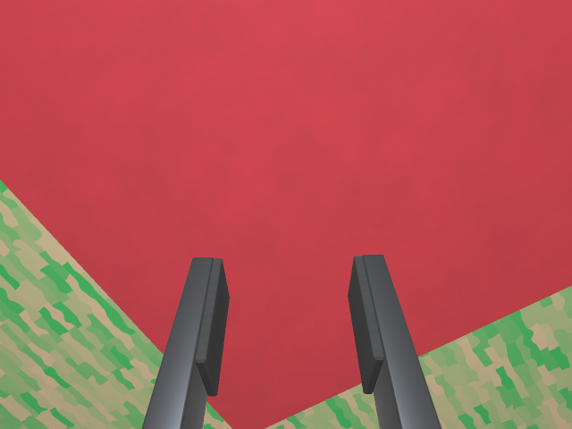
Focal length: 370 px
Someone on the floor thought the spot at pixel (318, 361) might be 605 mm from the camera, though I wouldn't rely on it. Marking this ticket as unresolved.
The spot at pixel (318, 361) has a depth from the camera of 494 mm.
